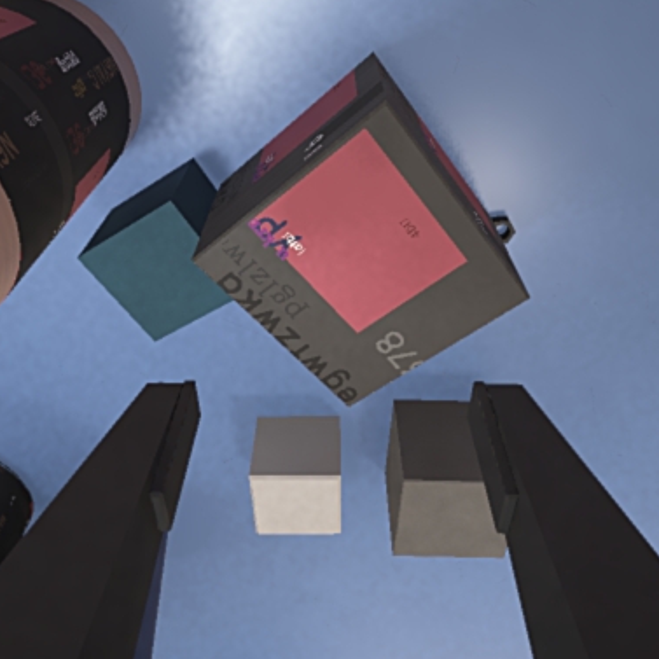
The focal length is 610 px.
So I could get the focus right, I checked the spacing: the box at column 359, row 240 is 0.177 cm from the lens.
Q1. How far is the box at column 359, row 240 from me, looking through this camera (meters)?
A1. I think there's been a mix-up: it looks like 0.177 meters, not 0.177 cm.

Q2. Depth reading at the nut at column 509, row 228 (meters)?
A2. about 0.236 meters

